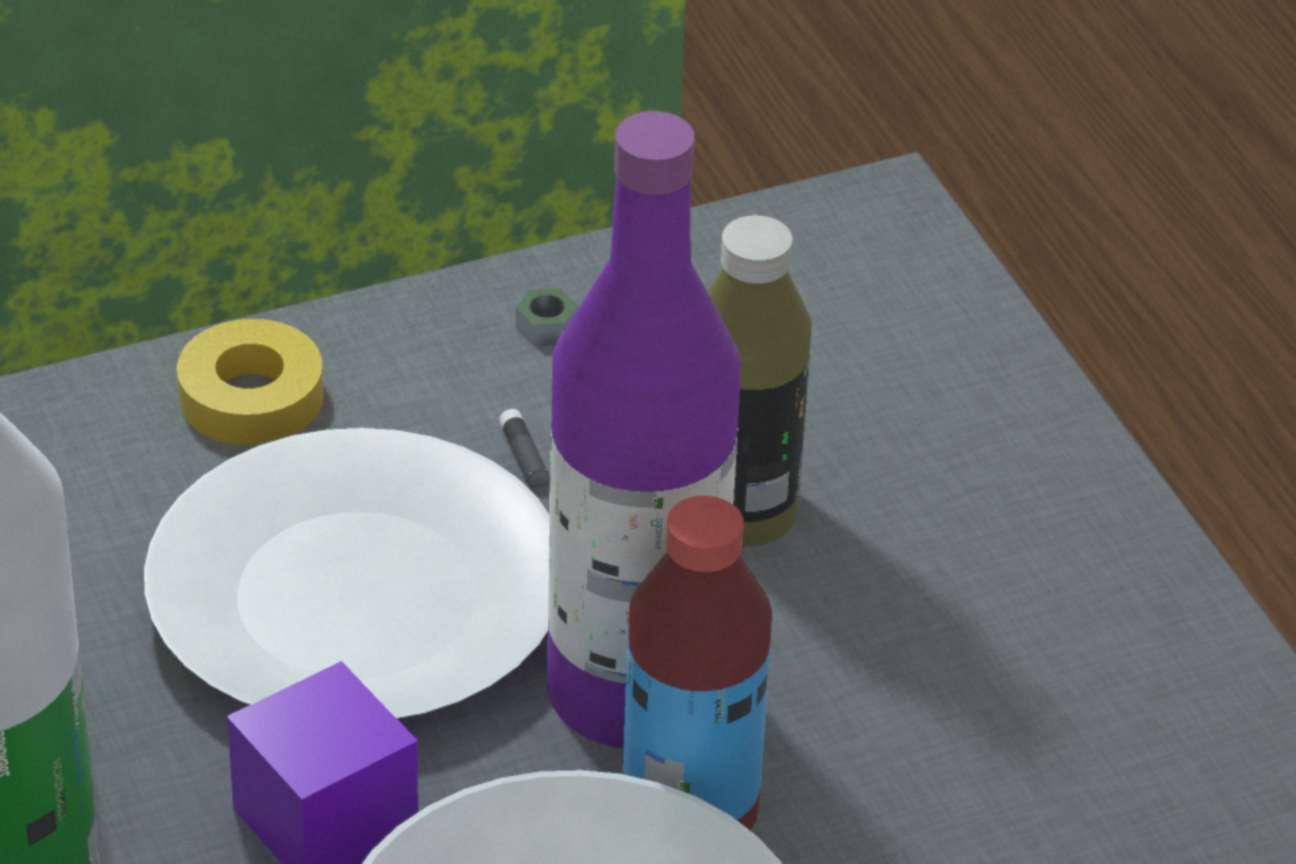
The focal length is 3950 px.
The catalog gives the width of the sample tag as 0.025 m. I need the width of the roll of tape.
0.07 m
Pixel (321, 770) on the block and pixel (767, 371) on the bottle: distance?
They're about 0.27 m apart.
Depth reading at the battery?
1.81 m from the camera.
